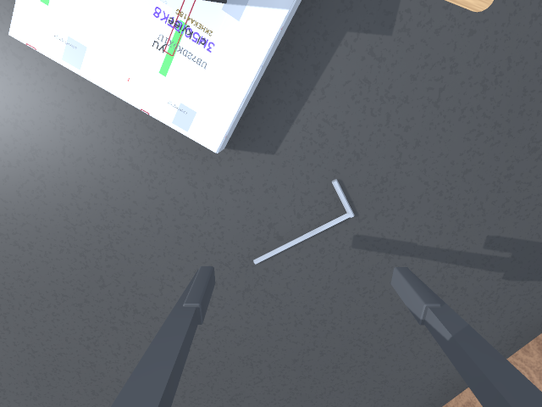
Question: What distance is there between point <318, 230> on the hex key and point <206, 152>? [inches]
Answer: 3.9

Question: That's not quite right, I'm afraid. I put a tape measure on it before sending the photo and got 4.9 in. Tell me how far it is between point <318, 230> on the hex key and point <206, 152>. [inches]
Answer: 4.9

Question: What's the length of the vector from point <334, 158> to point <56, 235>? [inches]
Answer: 10.8

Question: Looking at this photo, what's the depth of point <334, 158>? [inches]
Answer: 8.7

